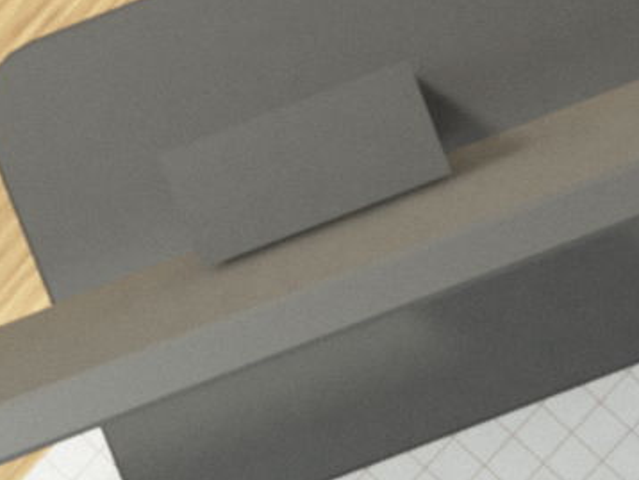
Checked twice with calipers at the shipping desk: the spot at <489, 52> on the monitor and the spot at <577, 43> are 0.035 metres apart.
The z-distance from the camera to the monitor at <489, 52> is 0.897 metres.
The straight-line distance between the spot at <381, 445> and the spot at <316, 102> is 0.36 metres.
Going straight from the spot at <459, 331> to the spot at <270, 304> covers 0.532 metres.
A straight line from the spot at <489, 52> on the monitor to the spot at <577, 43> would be 0.035 metres long.
